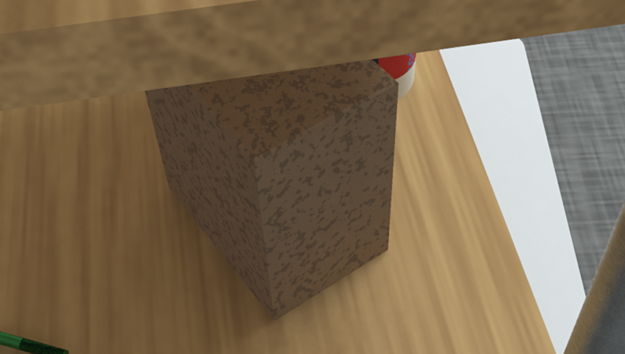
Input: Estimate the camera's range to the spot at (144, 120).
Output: Roughly 415 millimetres.
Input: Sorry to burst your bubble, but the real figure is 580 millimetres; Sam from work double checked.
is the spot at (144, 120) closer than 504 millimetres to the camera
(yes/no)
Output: No.
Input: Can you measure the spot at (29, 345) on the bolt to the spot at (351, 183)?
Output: Roughly 194 millimetres.
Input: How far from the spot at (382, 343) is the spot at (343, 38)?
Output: Roughly 273 millimetres.
